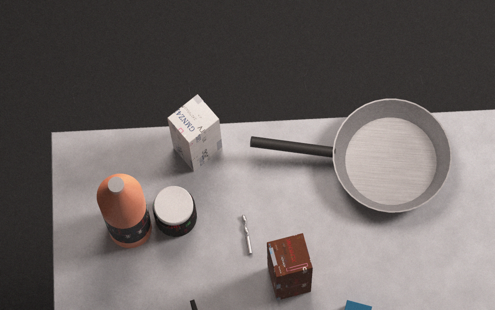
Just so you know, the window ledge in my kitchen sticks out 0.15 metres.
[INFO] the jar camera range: 3.32 metres
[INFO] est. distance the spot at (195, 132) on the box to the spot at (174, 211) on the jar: 0.17 metres
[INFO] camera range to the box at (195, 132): 3.27 metres
